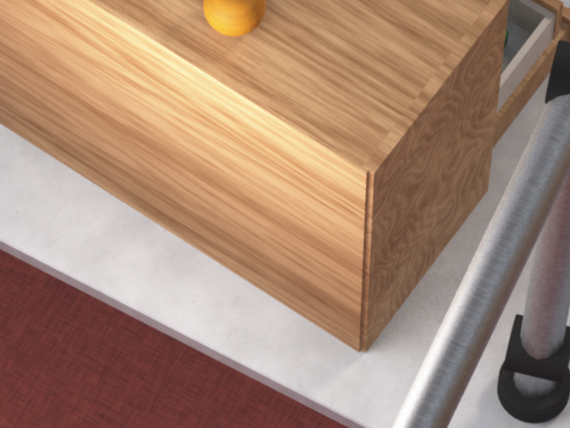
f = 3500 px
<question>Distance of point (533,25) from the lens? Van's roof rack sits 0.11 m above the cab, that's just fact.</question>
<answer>3.88 m.</answer>
